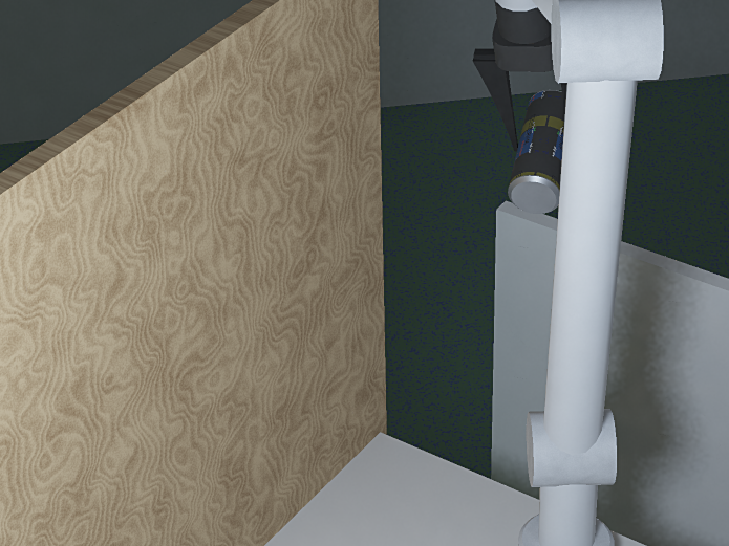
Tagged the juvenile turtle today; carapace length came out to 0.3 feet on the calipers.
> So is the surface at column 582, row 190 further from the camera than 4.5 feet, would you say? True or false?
True
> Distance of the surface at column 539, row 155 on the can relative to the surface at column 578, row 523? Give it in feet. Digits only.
1.2
